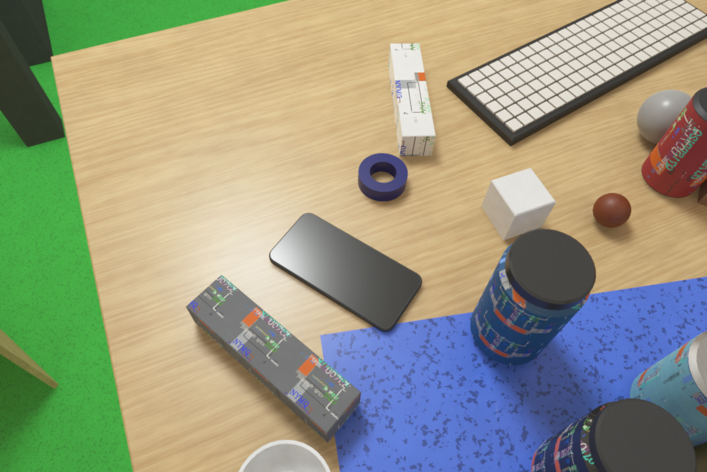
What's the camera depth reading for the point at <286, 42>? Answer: About 30.8 inches
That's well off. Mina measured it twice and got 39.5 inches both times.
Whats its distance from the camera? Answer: 39.5 inches
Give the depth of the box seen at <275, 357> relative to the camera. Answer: About 24.5 inches
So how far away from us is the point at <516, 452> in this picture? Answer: About 24.5 inches
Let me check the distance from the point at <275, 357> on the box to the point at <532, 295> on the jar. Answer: About 11.7 inches
